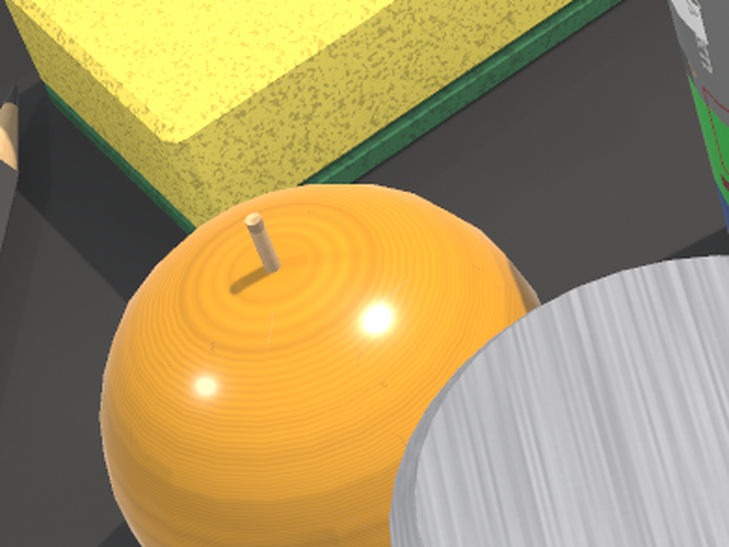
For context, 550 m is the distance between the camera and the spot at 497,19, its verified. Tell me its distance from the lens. That 550 m doesn't fit this picture. I'd estimate 550mm.
